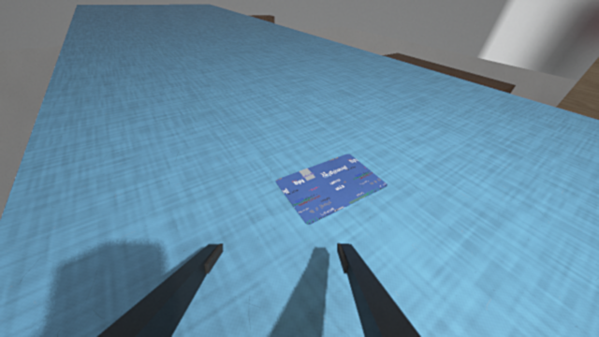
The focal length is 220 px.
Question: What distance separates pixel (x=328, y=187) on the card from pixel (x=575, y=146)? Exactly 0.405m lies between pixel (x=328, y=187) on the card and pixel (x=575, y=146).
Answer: It comes to 0.405m.

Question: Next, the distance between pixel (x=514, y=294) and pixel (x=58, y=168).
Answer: It comes to 0.458m.

